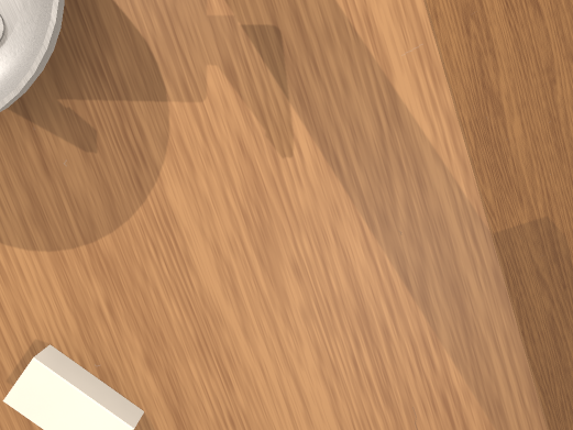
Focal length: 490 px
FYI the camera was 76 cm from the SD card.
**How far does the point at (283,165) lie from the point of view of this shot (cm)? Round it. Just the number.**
32

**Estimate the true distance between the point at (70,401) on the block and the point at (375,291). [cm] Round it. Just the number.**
22

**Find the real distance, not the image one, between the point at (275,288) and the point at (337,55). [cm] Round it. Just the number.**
16

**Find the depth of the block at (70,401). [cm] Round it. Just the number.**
32

